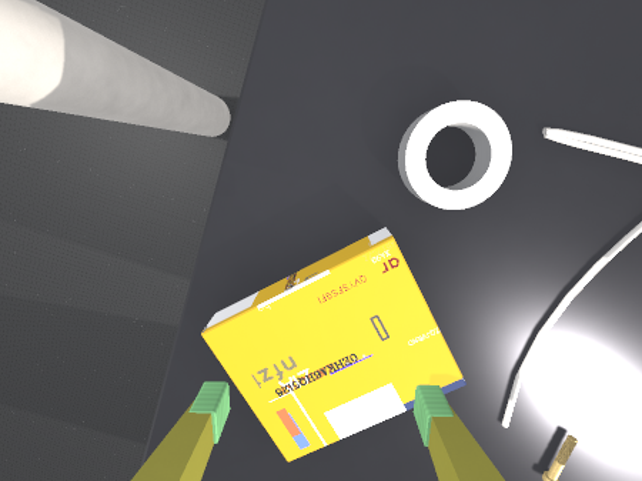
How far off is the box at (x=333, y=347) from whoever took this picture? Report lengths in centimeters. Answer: 18.6 centimeters, roughly.
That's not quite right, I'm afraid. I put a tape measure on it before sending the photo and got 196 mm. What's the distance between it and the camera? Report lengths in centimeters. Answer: From what you told me, 19.6 centimeters.
